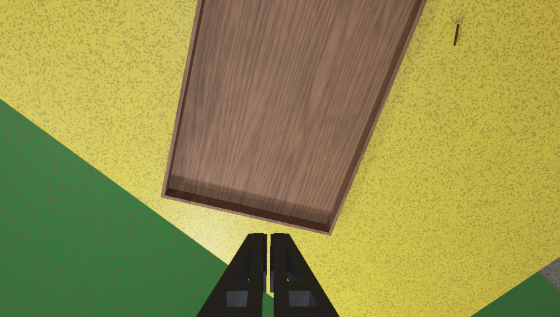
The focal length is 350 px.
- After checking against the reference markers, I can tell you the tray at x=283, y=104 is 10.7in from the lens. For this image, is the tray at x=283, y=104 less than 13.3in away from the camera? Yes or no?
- Yes
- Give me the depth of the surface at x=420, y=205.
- ~12.4in
